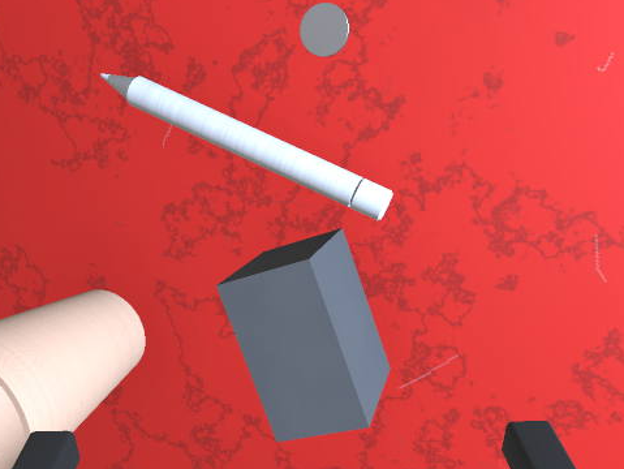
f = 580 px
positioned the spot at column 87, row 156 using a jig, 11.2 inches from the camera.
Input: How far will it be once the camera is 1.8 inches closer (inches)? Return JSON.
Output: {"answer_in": 9.4}
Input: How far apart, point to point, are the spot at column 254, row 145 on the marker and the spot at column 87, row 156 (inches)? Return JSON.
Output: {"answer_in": 3.7}
